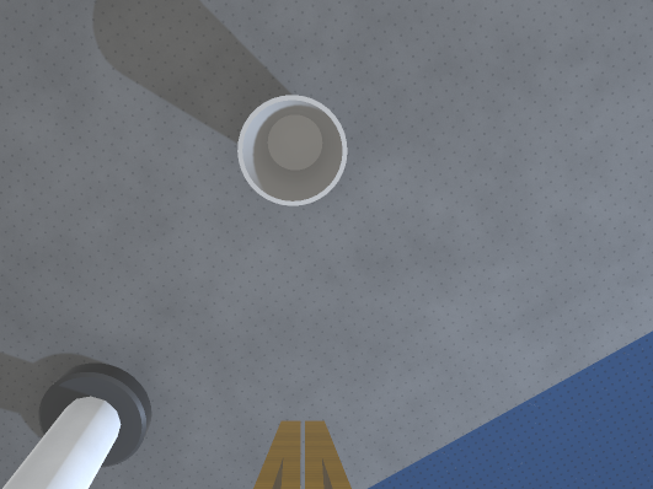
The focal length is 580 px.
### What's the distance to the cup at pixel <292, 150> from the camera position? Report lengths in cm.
44.1 cm

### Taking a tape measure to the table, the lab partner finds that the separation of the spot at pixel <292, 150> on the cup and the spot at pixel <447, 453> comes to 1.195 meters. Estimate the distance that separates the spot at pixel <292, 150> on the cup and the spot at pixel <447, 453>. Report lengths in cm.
119.5 cm

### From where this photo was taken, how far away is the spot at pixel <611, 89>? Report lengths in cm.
44.3 cm

